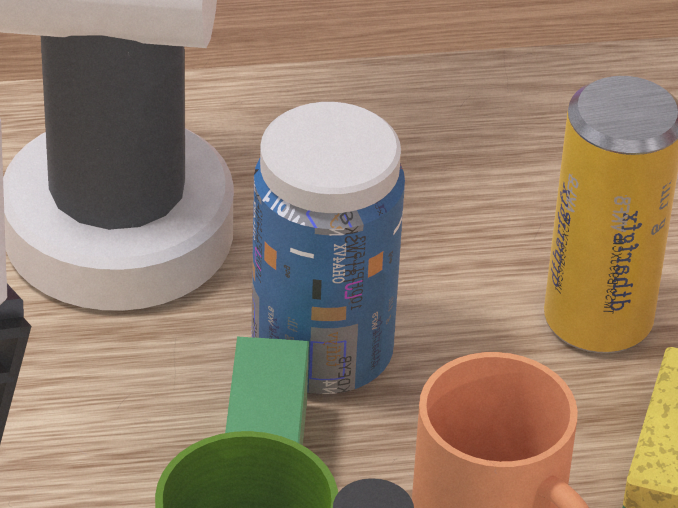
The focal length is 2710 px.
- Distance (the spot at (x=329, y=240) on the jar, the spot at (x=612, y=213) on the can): 13.3 centimetres
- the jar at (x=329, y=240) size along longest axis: 13.9 centimetres
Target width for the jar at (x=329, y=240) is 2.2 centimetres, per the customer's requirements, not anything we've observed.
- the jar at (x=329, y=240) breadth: 6.7 centimetres
